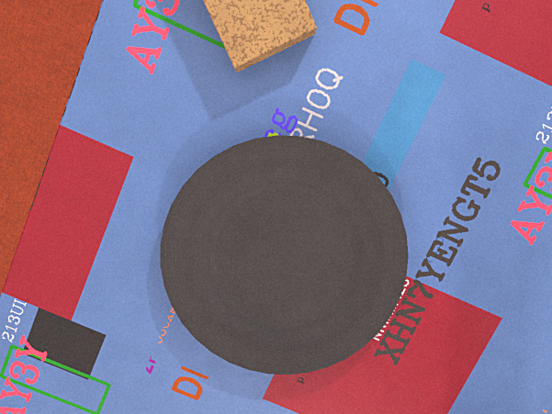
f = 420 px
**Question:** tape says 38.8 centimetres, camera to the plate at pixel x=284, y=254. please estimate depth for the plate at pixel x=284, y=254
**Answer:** 38.8 centimetres

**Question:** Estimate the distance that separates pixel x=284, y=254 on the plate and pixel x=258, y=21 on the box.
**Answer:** 20 centimetres

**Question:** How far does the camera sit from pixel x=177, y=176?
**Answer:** 38.1 centimetres

